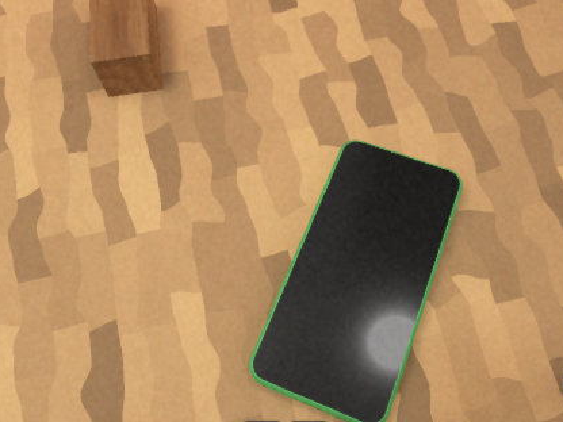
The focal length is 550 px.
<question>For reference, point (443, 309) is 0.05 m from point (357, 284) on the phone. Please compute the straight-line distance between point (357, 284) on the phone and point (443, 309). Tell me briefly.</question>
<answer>Straight-line distance, point (357, 284) on the phone to point (443, 309): 0.05 m.</answer>
